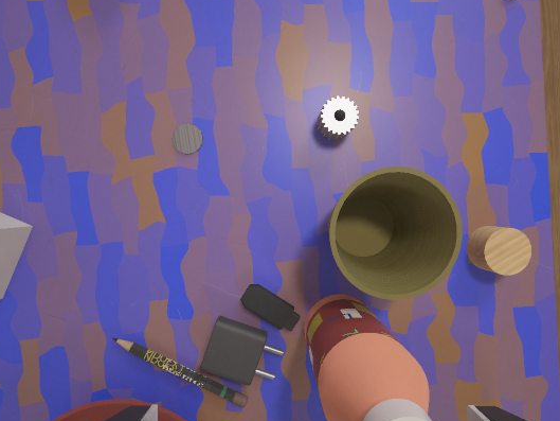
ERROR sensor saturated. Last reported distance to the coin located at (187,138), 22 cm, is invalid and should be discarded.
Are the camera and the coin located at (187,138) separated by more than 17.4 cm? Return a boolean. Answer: true
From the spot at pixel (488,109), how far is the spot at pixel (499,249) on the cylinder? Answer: 10.5 cm
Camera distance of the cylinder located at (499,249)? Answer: 25.6 cm
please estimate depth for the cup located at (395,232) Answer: 27 cm
